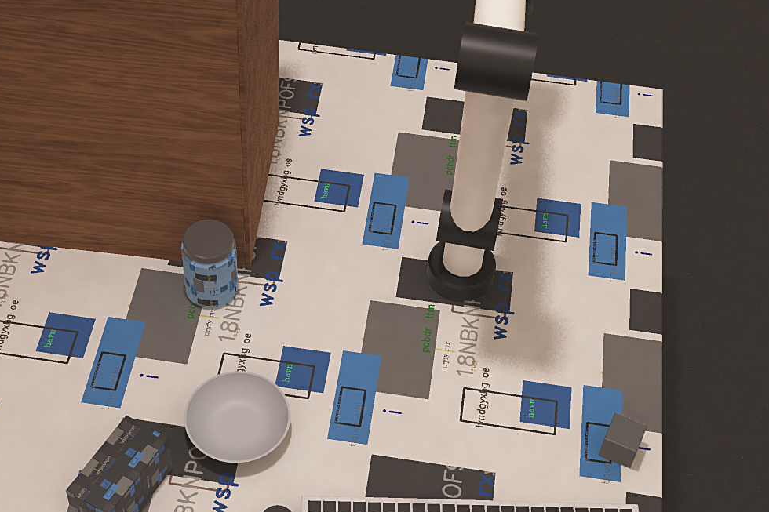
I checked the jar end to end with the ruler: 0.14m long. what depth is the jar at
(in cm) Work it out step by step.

Real span = 14.0 cm, as given
Edges: (206, 219), (213, 308)
Apparent span = √((213 - 206)² + (308 - 219)²) = 89 px
Focal length ≈ 1340 px
Distance = focal length × real span / apparent span = 1340 × 14.0 / 89 = 210.8 cm
